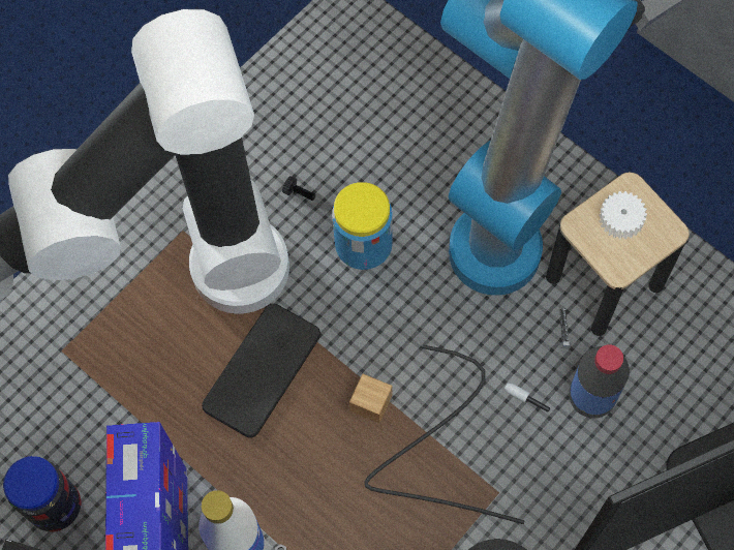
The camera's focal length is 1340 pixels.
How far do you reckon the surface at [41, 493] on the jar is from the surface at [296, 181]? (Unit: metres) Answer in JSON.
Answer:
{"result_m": 0.51}
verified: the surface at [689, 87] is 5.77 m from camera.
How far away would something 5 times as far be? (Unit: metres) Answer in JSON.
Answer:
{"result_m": 28.85}
